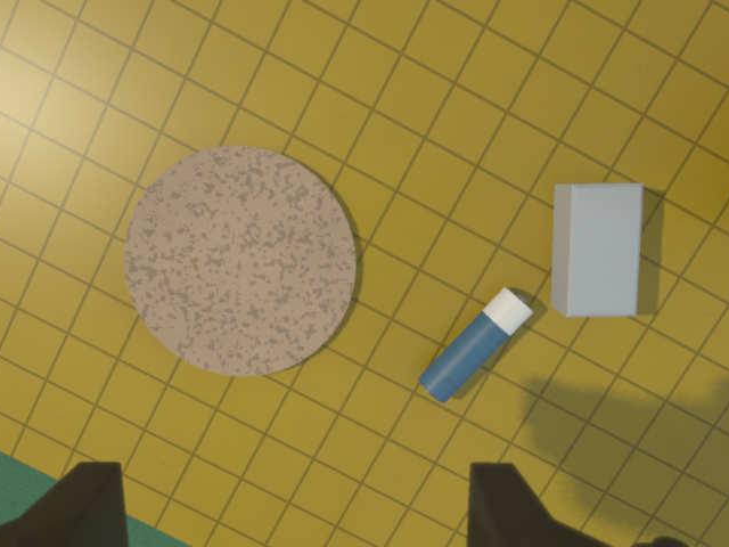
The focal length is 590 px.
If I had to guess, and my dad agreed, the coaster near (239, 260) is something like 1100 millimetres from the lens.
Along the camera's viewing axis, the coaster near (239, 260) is 232 millimetres out.
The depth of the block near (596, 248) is 213 millimetres.
